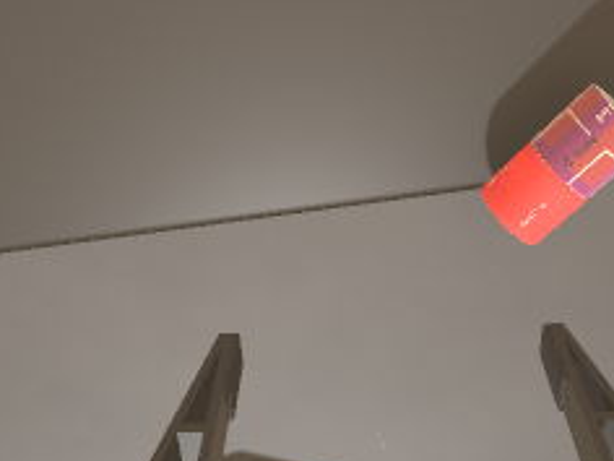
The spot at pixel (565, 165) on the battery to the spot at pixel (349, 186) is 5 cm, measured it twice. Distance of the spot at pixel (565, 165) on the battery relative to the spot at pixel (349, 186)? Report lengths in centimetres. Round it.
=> 5
